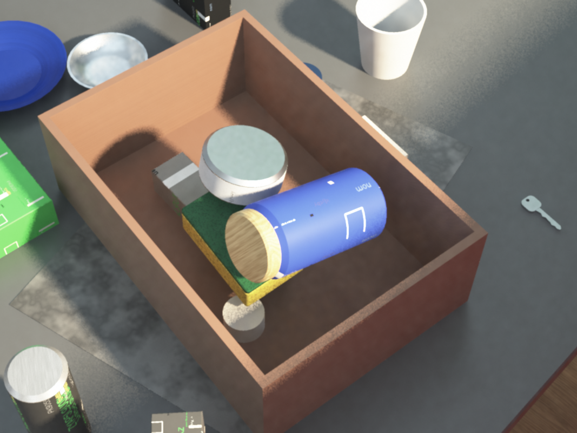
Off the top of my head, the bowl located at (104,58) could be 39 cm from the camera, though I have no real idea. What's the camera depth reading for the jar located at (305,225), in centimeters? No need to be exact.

87

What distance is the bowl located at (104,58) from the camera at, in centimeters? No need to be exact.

120

